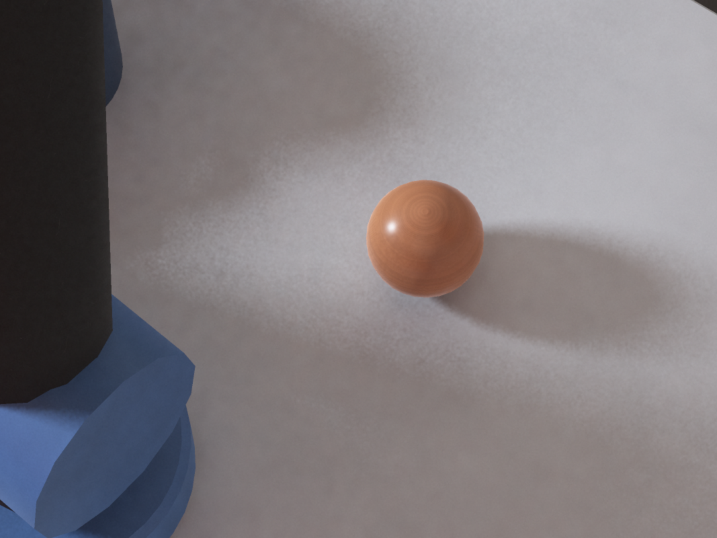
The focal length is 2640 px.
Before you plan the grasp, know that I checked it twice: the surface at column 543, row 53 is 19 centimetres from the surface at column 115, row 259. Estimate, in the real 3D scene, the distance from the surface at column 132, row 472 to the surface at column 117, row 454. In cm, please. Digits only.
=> 2.4
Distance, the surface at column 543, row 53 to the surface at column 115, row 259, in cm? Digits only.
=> 19
